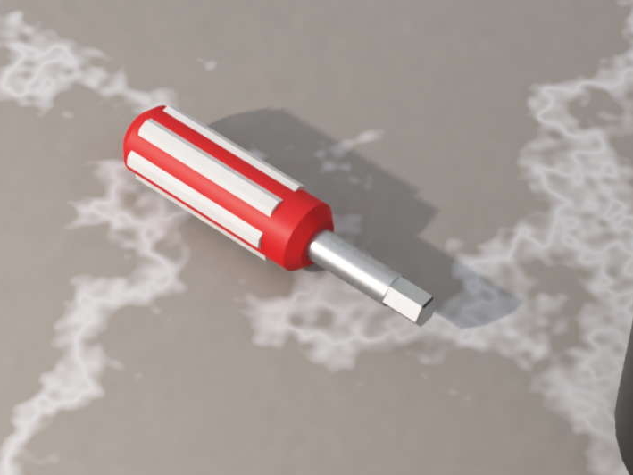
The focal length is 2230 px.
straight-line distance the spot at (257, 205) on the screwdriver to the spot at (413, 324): 1.8 inches
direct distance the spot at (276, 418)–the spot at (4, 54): 5.4 inches
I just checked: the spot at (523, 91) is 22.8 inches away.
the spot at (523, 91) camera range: 22.8 inches
